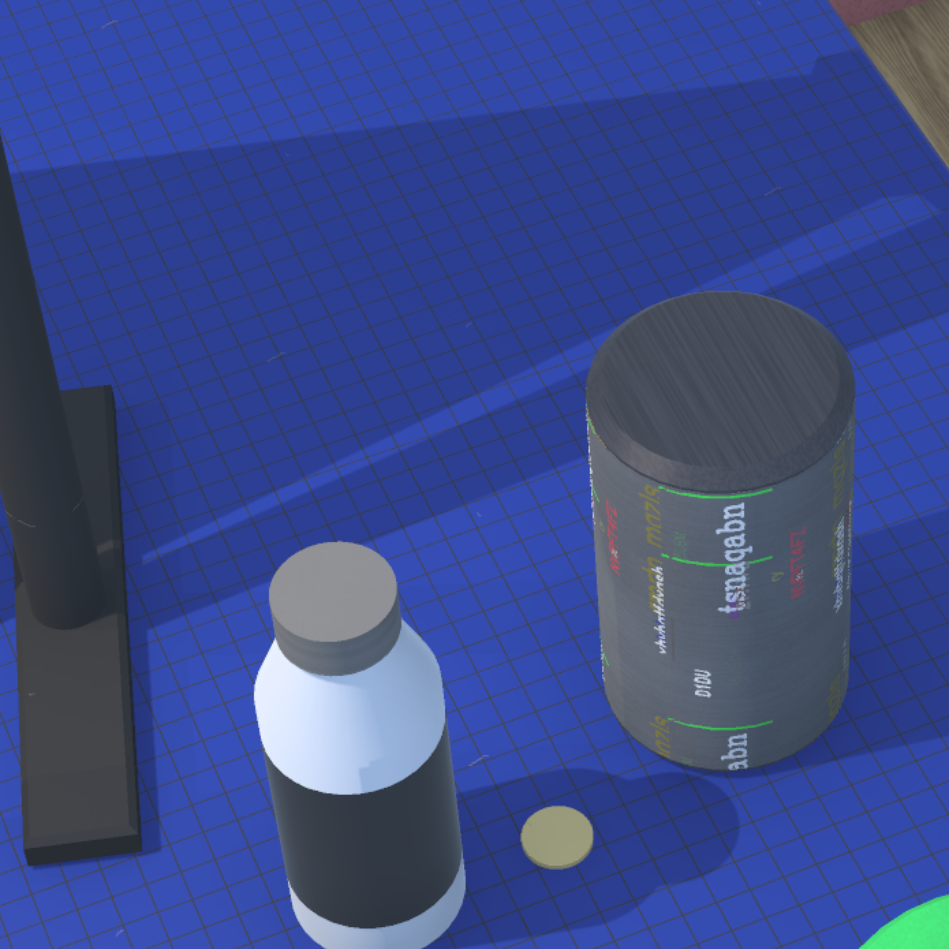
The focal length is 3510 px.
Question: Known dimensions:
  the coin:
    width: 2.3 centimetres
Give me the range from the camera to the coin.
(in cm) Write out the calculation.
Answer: Real size = 2.3 cm (as stated)
Endpoints: (522, 837), (593, 837)
Apparent size = 593 - 522 = 71 px
Depth = focal length * real size / apparent size = 3510 * 2.3 / 71 = 113.7 cm
